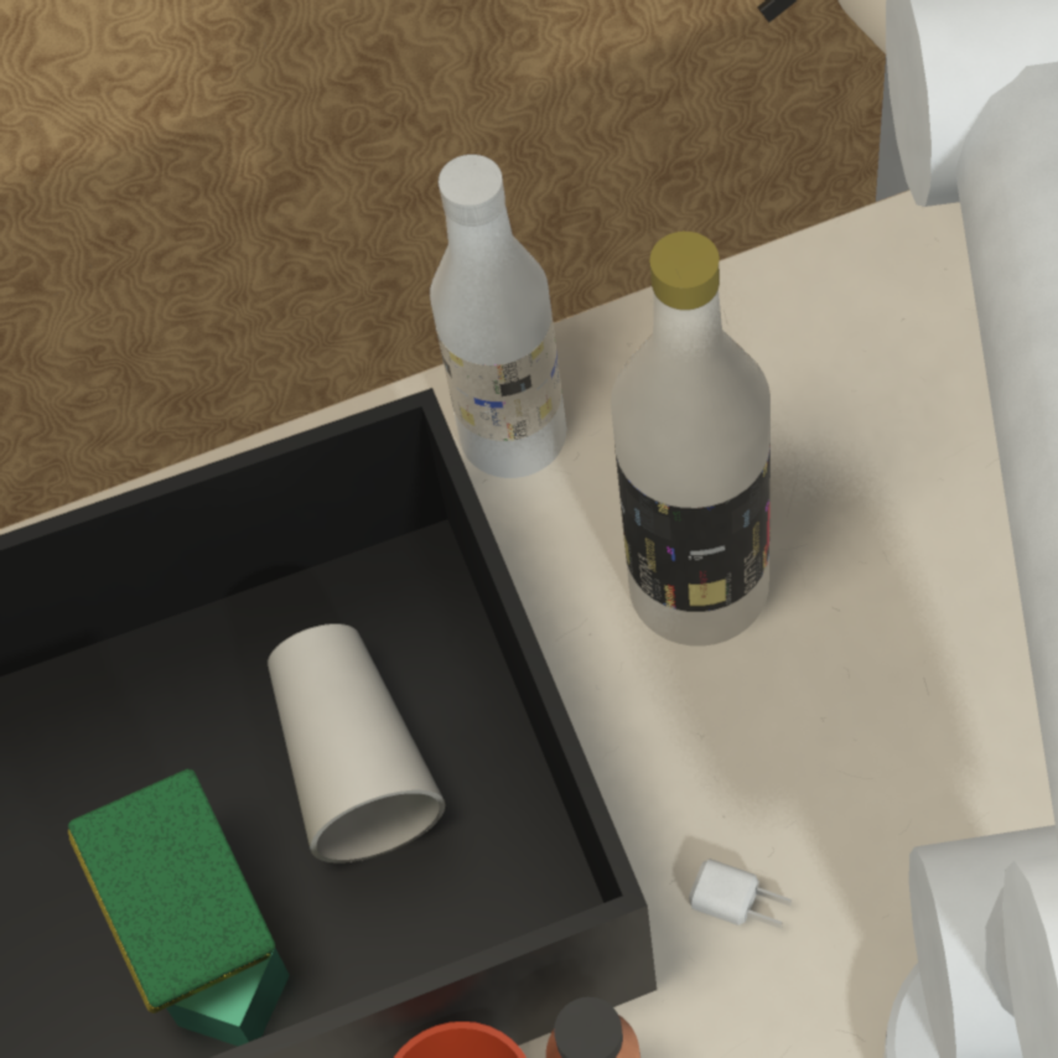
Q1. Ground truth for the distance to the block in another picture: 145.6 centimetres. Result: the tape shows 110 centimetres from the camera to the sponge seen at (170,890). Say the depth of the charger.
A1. 118.5 centimetres.

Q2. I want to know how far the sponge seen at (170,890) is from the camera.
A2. 110 centimetres, going by the figure you gave.

